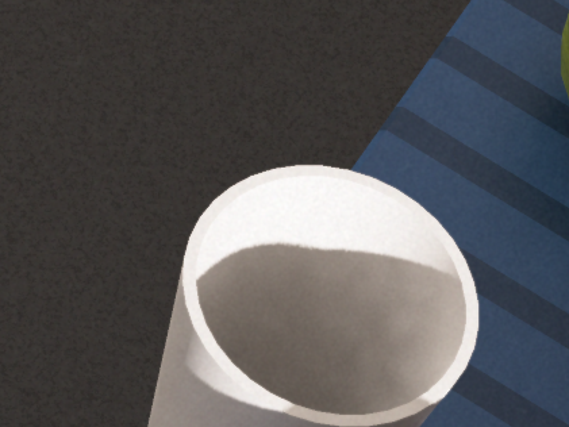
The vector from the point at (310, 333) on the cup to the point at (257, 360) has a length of 1.9 cm.
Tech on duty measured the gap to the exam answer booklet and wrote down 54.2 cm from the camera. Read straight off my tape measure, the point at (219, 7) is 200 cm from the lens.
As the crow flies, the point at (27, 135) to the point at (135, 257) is 10.1 cm.
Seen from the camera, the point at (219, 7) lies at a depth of 200 cm.
